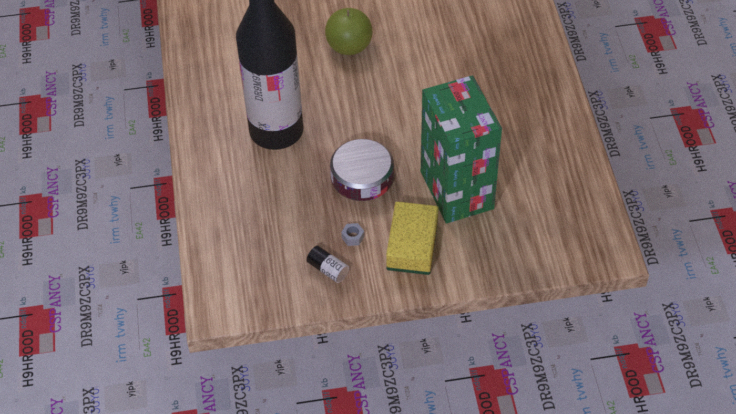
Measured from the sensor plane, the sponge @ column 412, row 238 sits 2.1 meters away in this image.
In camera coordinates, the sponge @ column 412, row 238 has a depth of 2.1 meters.
